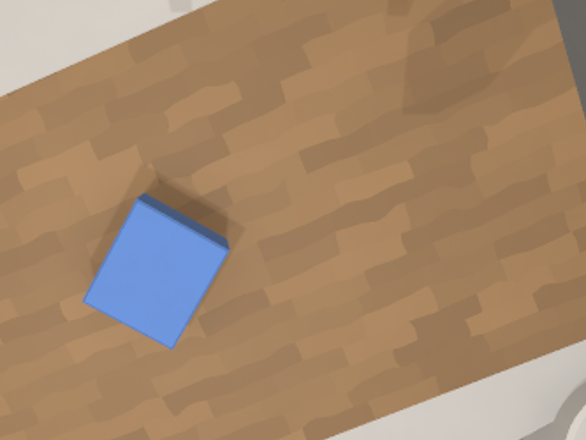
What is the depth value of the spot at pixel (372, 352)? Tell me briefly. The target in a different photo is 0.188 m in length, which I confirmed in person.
The depth is 0.44 m.
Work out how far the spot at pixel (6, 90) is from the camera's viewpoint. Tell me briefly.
It's roughly 0.395 m from the lens.
